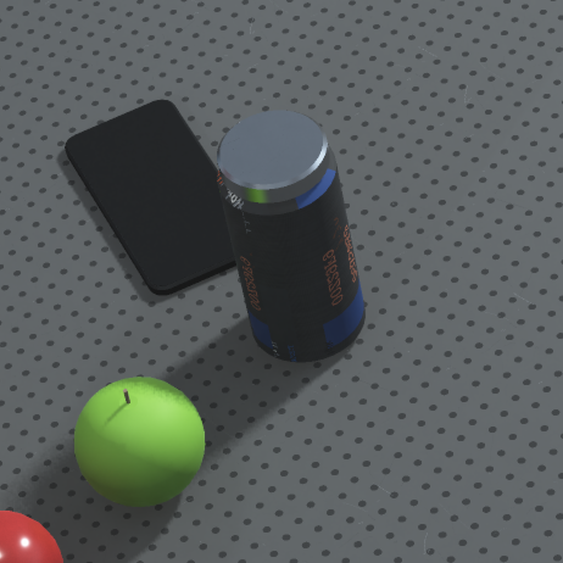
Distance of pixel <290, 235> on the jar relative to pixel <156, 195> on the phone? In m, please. 0.21
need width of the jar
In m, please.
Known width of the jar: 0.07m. 0.07
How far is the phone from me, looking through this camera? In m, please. 2.28
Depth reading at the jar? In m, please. 2.09
